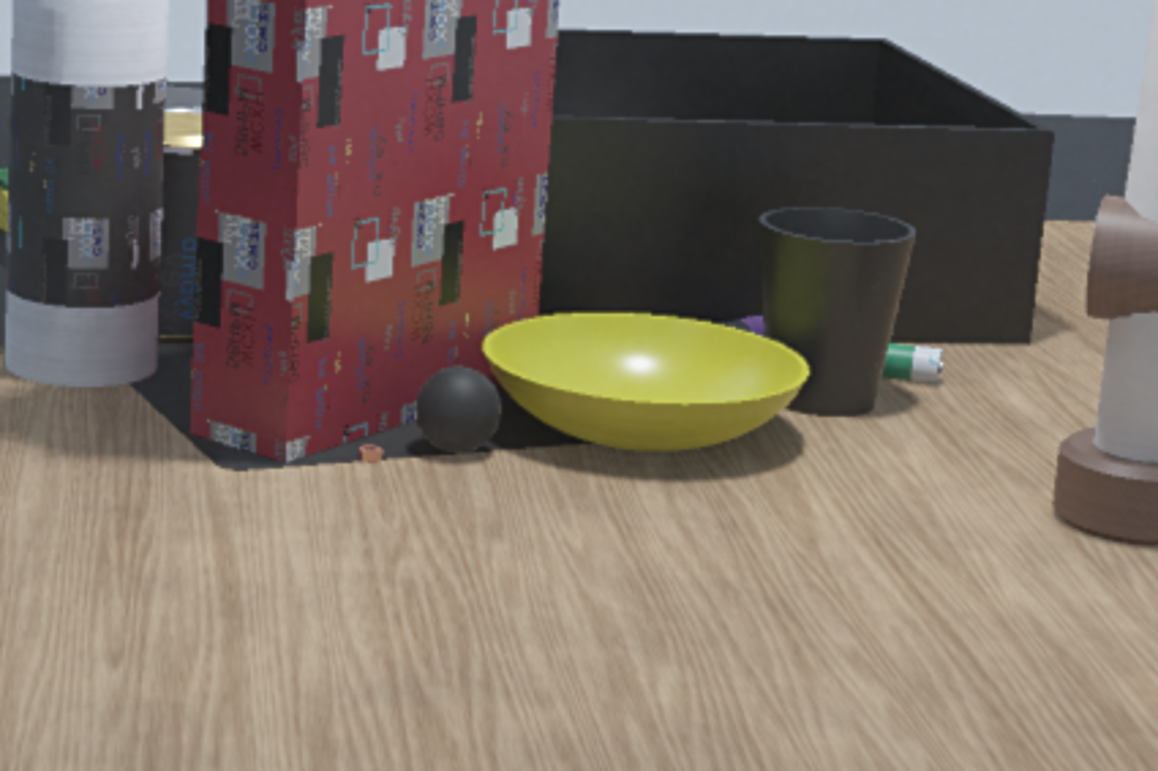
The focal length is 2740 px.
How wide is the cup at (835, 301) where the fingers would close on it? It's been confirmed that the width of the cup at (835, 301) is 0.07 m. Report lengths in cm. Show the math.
True size ~ 7.0 cm, as given
So the width is 7.0 cm.
